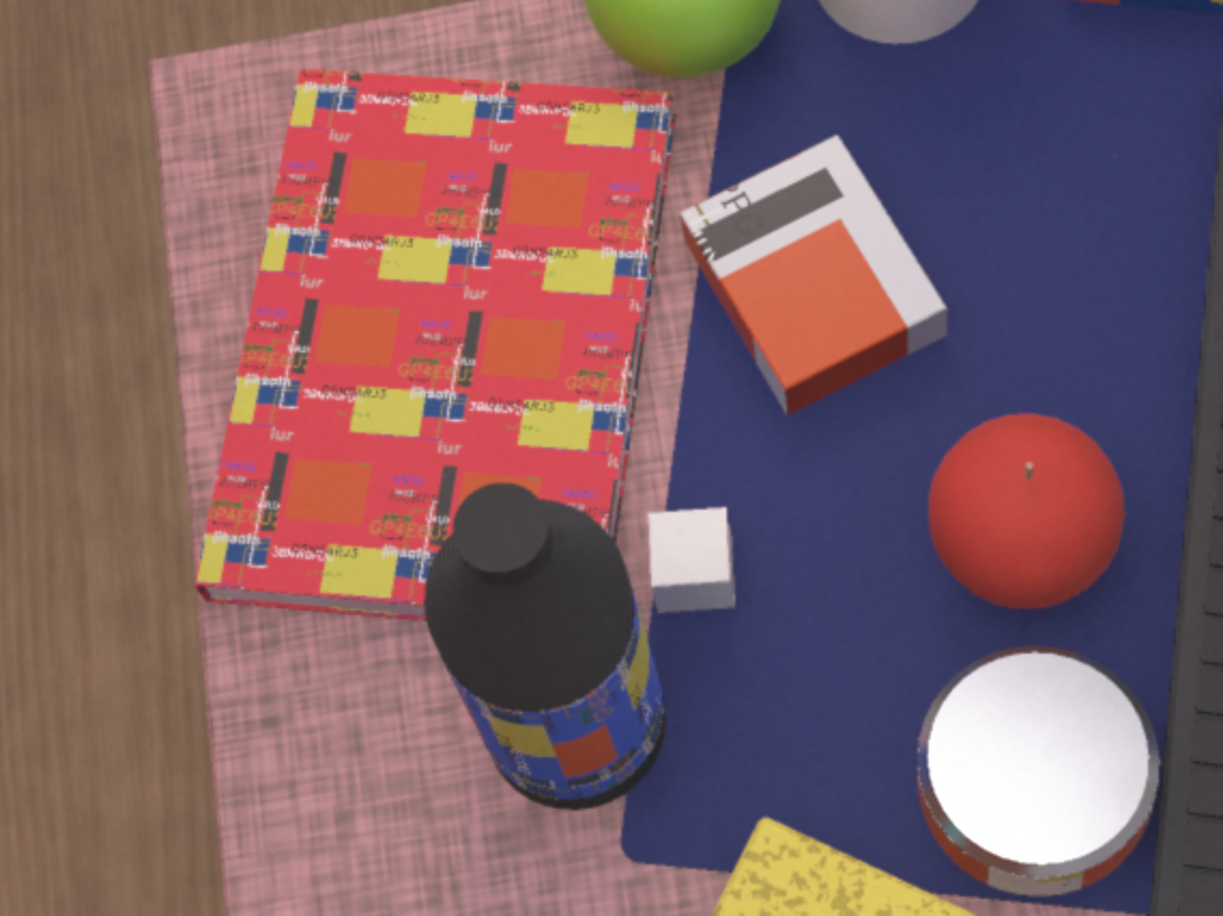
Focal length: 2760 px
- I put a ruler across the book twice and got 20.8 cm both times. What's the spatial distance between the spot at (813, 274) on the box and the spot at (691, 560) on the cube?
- 16.8 cm.
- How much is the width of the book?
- 20.8 cm.
